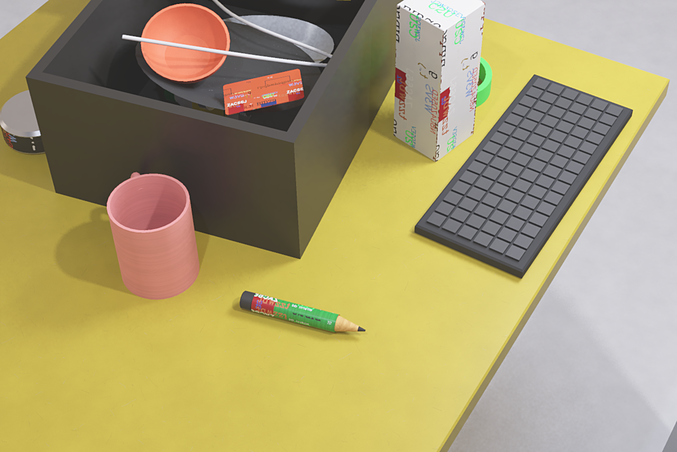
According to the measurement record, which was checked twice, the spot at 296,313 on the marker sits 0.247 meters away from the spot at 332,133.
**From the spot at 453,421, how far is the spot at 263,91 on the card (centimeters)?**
I get 49.6 cm.

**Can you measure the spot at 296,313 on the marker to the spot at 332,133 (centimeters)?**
According to the information above, 24.7 cm.

